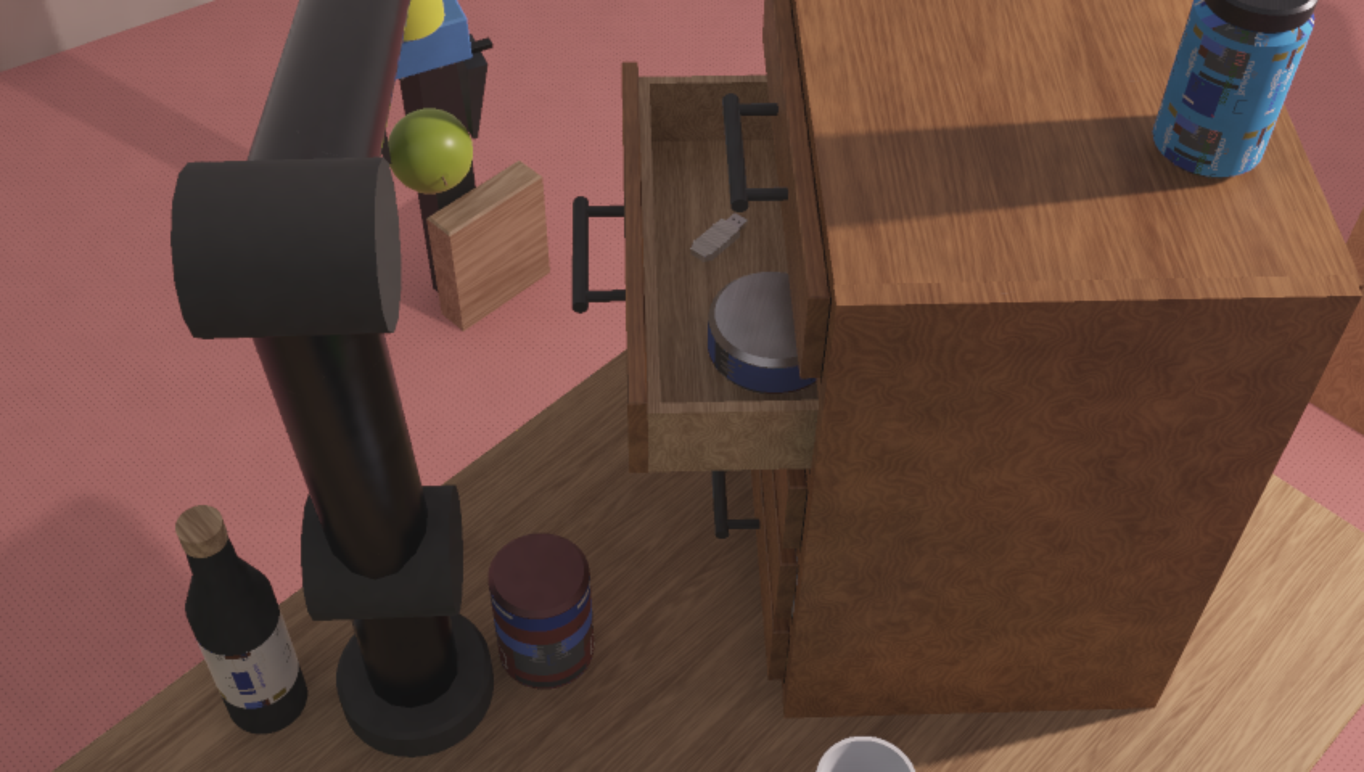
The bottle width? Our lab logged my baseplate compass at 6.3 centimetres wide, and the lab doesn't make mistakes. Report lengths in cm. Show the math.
Distance from the camera ≈ 106.6 cm
Edges: (195, 634), (277, 603)
Span in pixels = √((277 − 195)² + (634 − 603)²) = 88 px
Focal length ≈ 1560 px
Real span = distance from the camera × span in pixels / focal length = 106.6 × 88 / 1560 = 6.0 cm
